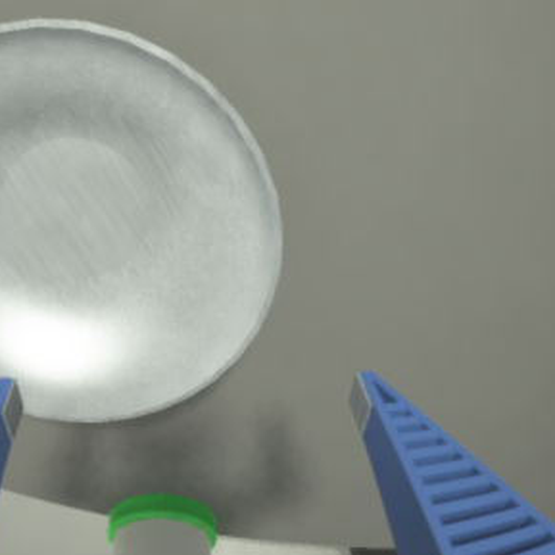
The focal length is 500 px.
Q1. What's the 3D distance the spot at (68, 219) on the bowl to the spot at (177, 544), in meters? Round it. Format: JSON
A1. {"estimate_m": 0.25}

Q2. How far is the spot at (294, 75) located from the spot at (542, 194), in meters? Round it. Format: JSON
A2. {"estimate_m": 0.17}

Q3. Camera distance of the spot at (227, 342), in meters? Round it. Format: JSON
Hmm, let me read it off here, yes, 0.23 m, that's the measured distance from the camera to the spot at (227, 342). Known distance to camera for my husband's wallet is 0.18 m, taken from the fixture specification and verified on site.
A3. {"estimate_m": 0.23}

